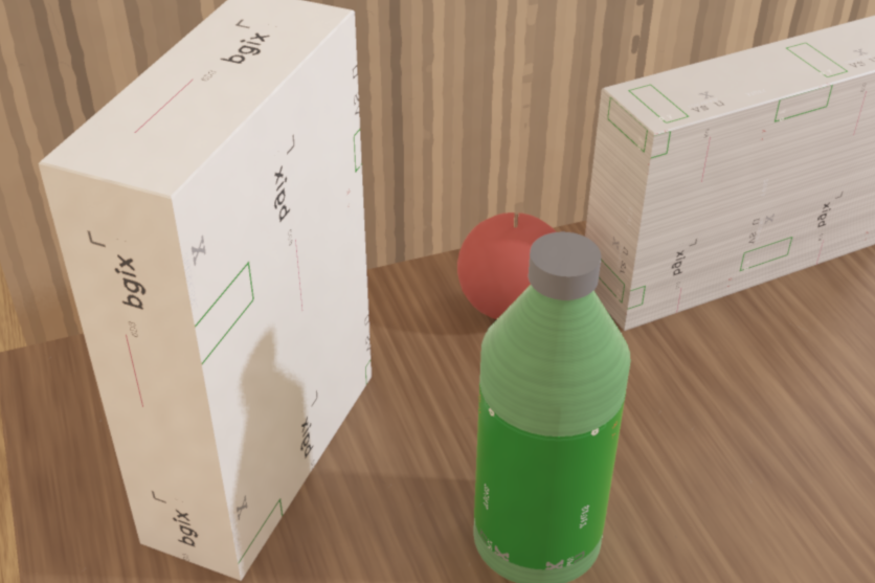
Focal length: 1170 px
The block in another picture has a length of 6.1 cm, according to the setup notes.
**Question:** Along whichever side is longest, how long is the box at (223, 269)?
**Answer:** It comes to about 26.9 cm.

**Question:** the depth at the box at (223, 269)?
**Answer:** It's about 49.1 cm away.

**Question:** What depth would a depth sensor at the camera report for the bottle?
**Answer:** I'd say 51.3 cm.

